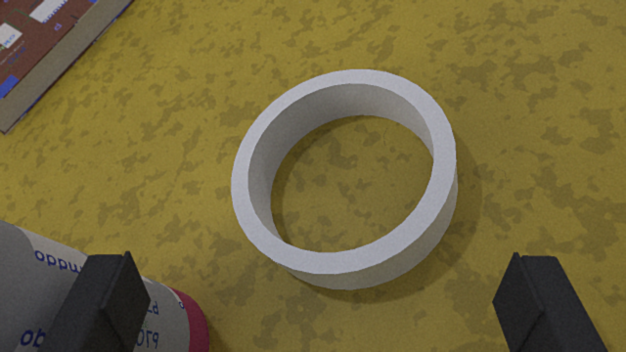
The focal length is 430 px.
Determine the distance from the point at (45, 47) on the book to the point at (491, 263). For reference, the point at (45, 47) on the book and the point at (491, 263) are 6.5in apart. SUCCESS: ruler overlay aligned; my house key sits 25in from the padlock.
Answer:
I get 6.5in.
